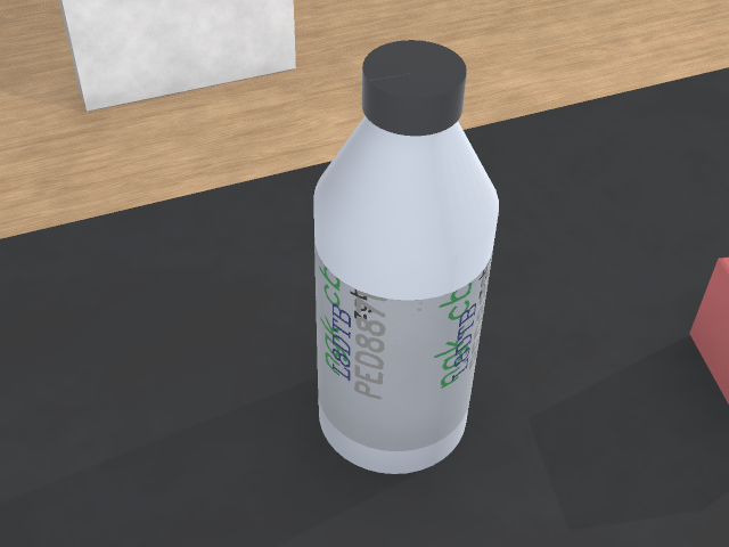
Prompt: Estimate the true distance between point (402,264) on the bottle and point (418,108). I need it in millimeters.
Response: Roughly 49 millimeters in a straight line.

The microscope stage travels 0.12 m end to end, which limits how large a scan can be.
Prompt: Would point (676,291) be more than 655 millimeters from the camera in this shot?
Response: no

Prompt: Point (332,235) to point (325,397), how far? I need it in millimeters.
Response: Straight line: 87 millimeters.

